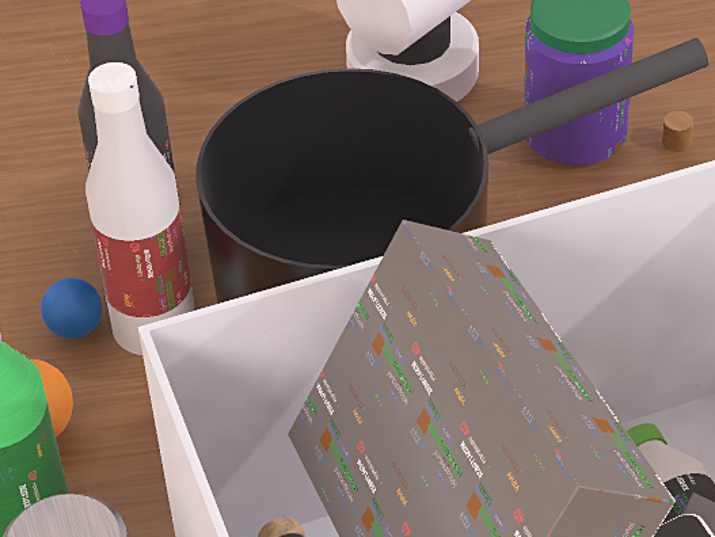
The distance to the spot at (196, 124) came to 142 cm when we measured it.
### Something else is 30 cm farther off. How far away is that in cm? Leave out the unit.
172

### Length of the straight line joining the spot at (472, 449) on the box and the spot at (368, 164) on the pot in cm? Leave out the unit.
46

